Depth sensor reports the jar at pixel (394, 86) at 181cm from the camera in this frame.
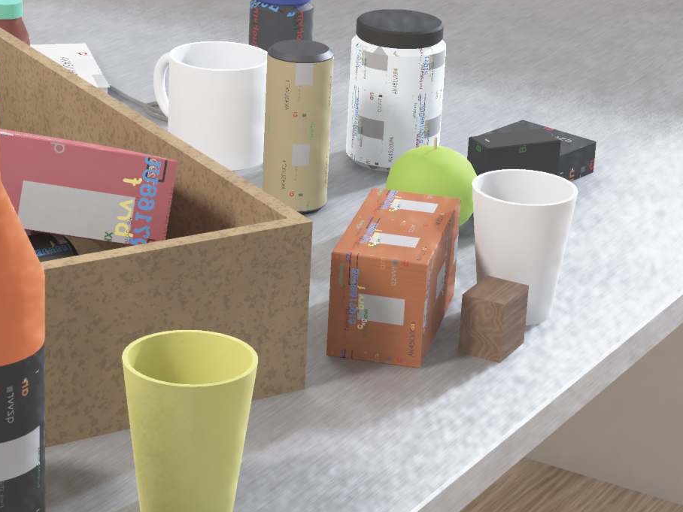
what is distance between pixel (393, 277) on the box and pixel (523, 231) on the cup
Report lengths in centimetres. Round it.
It comes to 12cm.

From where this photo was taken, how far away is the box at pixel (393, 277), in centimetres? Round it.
The depth is 145cm.

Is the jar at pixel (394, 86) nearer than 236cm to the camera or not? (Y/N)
Y

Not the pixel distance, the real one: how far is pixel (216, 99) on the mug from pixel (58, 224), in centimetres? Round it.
44cm

